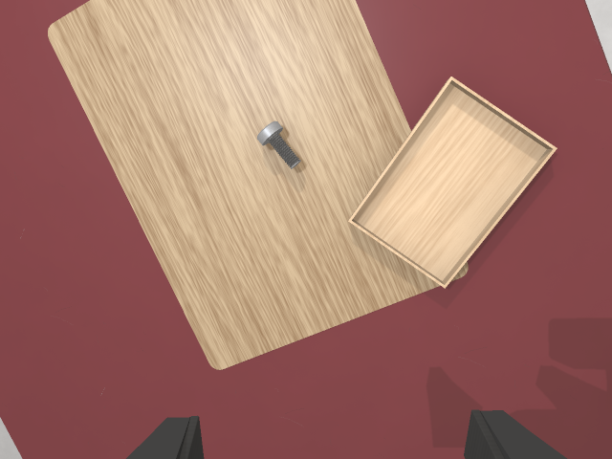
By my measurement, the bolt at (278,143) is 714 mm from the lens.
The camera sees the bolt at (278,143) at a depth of 714 mm.
